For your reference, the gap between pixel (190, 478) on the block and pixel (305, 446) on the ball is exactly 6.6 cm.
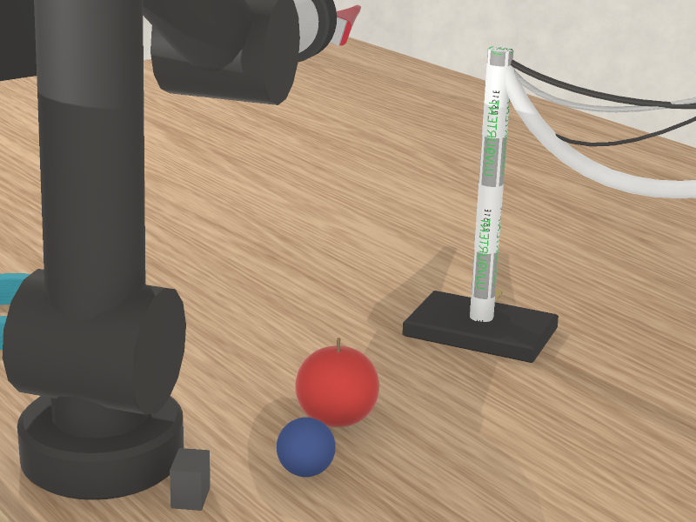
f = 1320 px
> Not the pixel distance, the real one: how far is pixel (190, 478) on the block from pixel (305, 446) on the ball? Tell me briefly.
6.6 cm, going by the figure you gave.
